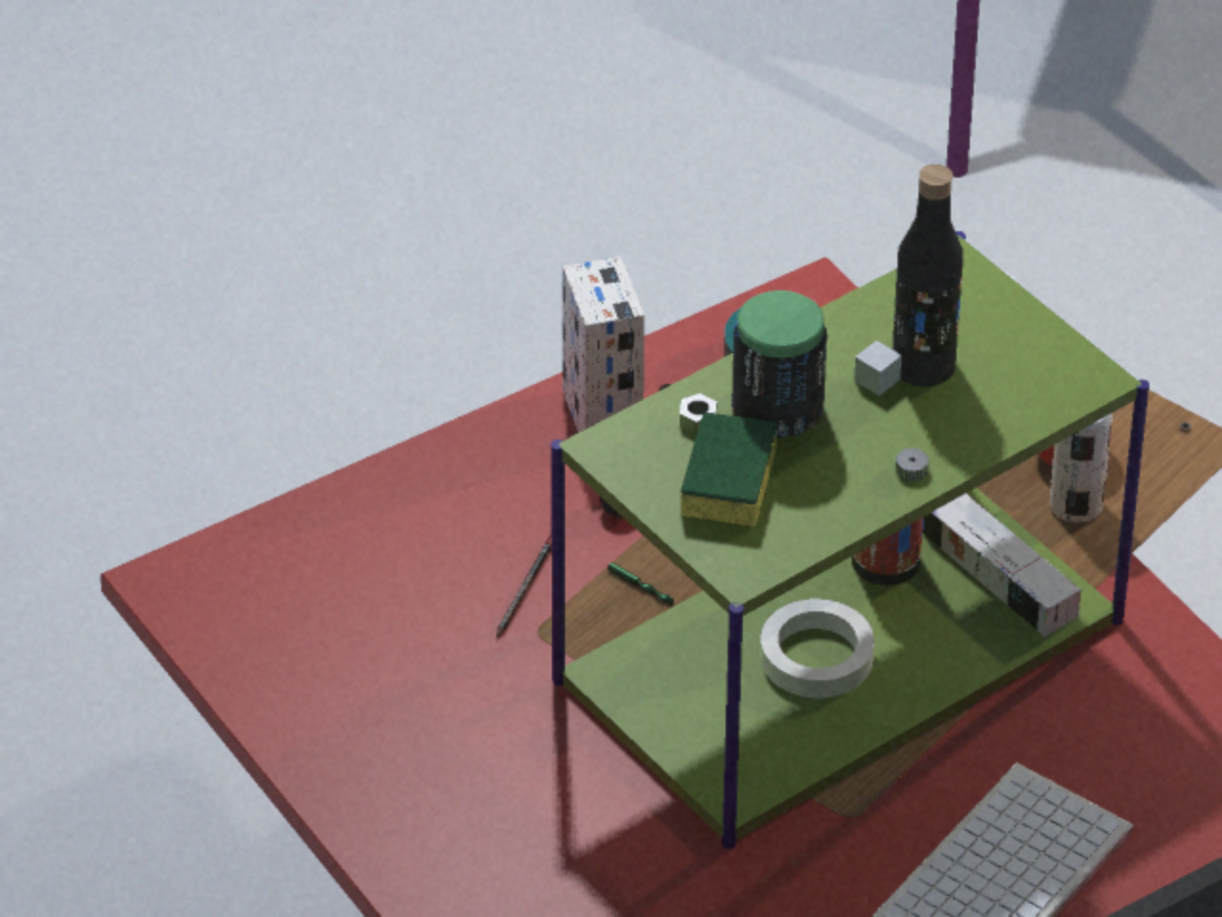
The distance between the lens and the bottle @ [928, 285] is 4.41 m.
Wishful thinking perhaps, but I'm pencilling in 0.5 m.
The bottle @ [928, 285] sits 4.41 m from the camera.
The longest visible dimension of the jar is 0.12 m.
